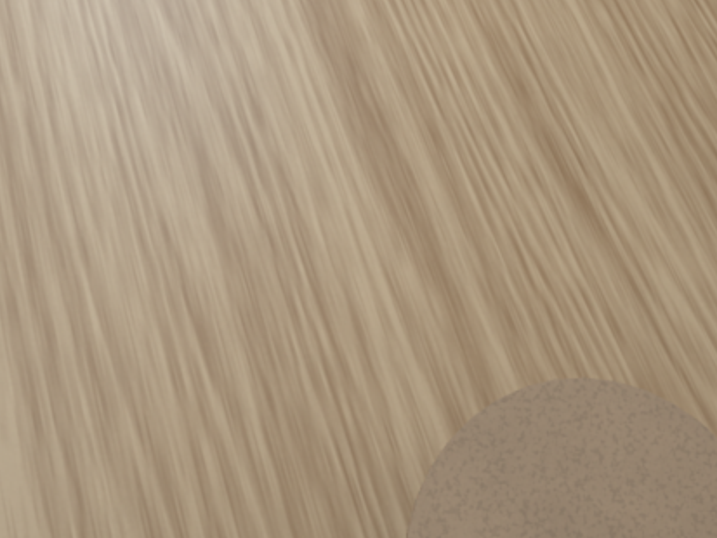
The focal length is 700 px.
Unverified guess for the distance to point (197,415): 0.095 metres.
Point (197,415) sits 0.156 metres from the camera.
